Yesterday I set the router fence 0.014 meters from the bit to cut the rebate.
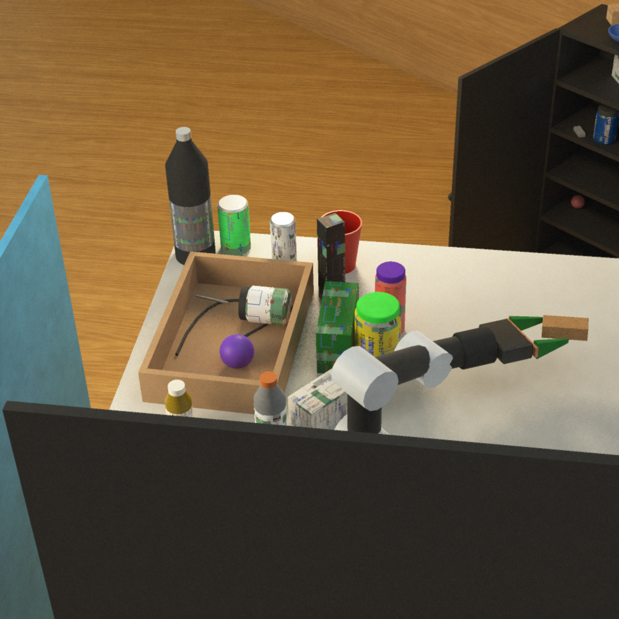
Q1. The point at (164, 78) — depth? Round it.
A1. roughly 5.2 meters

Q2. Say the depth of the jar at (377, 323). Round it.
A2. roughly 2.3 meters

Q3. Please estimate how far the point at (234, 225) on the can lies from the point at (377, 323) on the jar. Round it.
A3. roughly 0.5 meters

